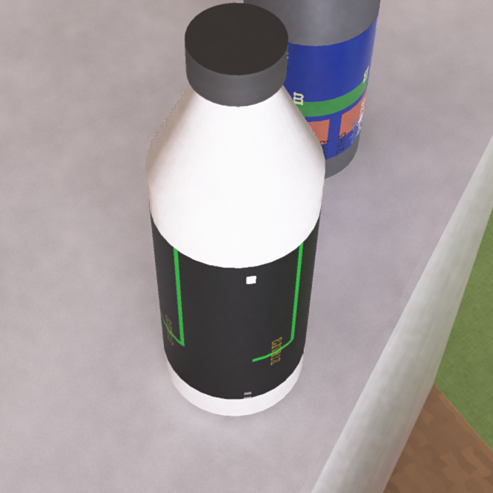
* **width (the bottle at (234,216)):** 57 millimeters.
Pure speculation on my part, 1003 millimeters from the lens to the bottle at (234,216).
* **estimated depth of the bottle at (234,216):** 323 millimeters.
